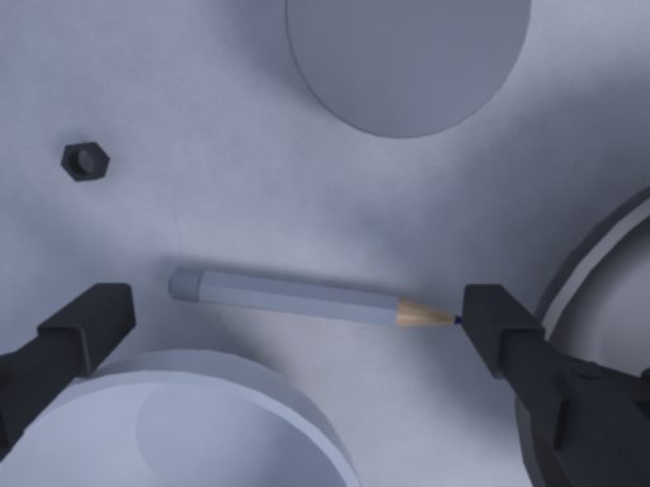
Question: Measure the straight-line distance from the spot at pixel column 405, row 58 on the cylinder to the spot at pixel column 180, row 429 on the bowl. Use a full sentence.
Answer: The distance from the spot at pixel column 405, row 58 on the cylinder to the spot at pixel column 180, row 429 on the bowl is 12.6 centimeters.

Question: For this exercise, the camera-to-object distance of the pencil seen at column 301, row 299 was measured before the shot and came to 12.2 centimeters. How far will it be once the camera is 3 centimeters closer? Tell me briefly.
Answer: That would be 9.2 centimeters.

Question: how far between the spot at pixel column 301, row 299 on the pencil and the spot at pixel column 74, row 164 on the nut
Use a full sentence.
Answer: From the spot at pixel column 301, row 299 on the pencil to the spot at pixel column 74, row 164 on the nut it is 7 centimeters.

